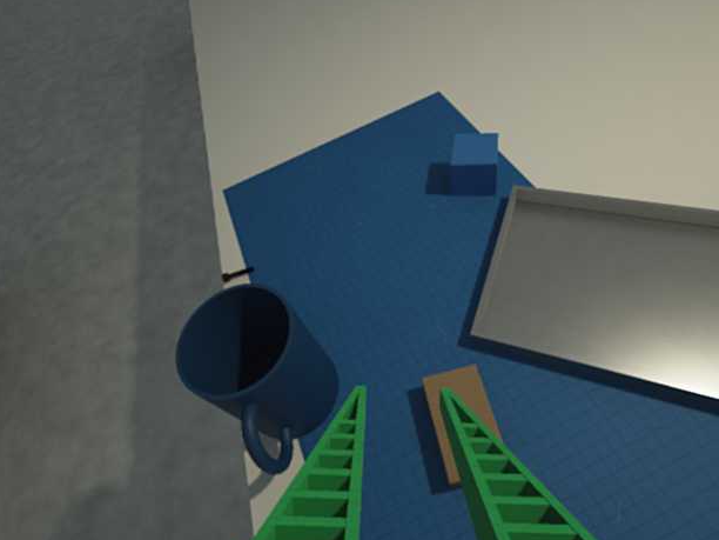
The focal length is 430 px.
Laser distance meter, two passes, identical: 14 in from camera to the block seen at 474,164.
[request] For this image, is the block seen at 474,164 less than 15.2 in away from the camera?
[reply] Yes
